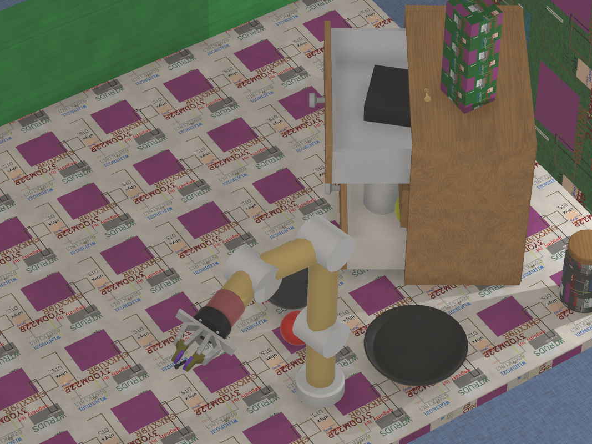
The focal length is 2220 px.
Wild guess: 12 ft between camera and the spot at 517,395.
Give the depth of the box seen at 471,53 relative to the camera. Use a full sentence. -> Seen from the camera, the box seen at 471,53 lies at a depth of 12.5 ft.
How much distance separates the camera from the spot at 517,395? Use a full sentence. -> Along the camera's viewing axis, the spot at 517,395 is 15.8 ft out.
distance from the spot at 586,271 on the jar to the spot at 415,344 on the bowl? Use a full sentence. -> The straight-line distance between the spot at 586,271 on the jar and the spot at 415,344 on the bowl is 1.1 ft.
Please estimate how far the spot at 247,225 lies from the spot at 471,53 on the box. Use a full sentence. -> Between the spot at 471,53 on the box and the spot at 247,225, the distance is 2.1 ft.
